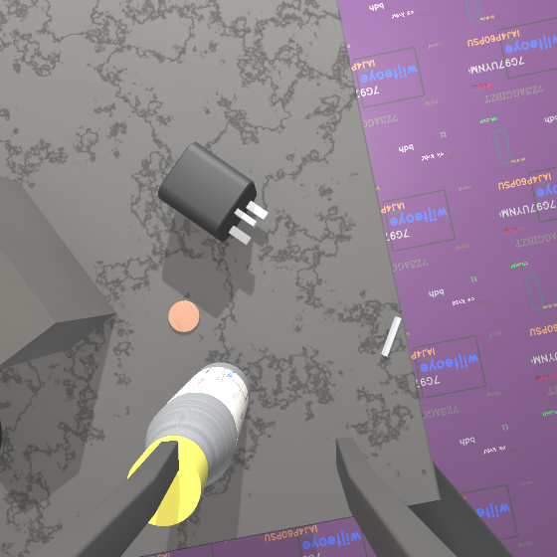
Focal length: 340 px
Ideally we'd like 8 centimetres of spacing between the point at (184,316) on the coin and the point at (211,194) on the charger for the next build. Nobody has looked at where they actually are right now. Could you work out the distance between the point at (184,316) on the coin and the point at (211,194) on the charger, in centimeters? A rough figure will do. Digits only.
10
